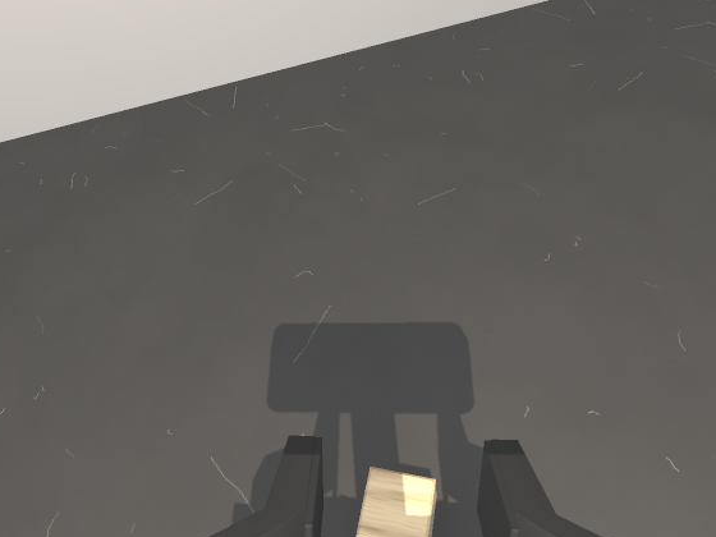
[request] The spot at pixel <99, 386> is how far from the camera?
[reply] 28.1 centimeters.
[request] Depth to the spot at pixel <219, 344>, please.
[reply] 28.7 centimeters.
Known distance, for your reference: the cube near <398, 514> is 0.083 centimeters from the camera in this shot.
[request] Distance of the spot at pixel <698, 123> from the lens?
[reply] 34.3 centimeters.
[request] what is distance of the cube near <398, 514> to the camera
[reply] That 0.083 centimeters doesn't fit this picture. I'd estimate 20.2 centimeters.
